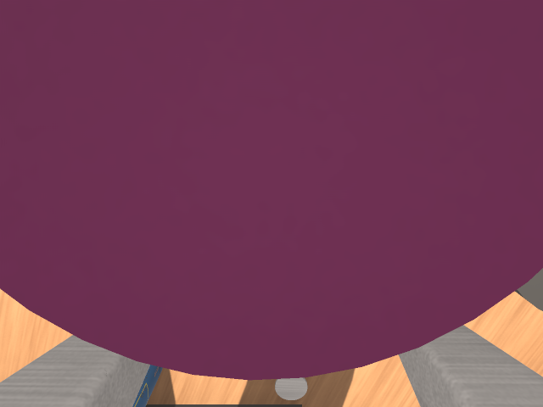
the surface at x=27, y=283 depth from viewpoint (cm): 1.3
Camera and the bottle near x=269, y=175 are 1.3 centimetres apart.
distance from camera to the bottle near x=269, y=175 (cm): 1.3
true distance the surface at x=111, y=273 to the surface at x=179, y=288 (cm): 0.3
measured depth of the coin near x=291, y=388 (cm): 23.1
